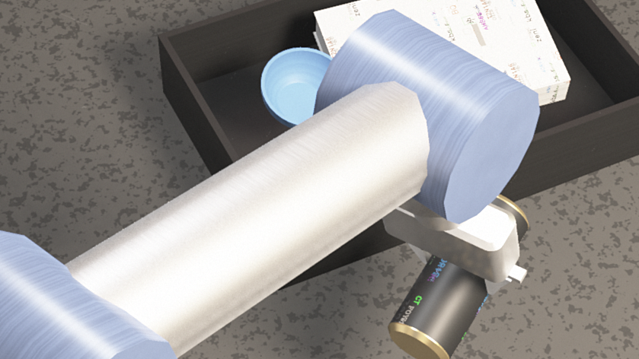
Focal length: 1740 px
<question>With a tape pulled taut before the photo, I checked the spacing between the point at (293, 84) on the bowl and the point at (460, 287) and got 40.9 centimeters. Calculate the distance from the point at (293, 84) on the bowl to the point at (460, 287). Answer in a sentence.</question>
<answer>The straight-line distance between the point at (293, 84) on the bowl and the point at (460, 287) is 40.9 centimeters.</answer>
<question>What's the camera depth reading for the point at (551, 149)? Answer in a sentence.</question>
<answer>The camera is separated from the point at (551, 149) by 183.5 centimeters.</answer>
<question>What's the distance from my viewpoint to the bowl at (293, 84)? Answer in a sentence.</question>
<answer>The camera is separated from the bowl at (293, 84) by 189.4 centimeters.</answer>
